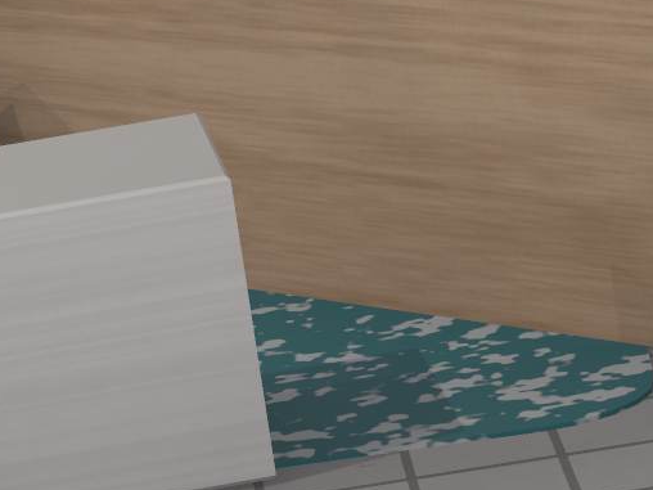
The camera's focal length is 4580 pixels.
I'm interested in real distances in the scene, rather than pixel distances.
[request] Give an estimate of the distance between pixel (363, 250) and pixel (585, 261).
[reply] Approximately 4 centimetres.
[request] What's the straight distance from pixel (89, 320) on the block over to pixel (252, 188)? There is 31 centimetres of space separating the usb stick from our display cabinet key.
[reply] Somewhere around 9 centimetres.
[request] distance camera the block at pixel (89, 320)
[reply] I'd estimate 55 centimetres.
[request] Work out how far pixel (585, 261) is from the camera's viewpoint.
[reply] 59 centimetres, roughly.
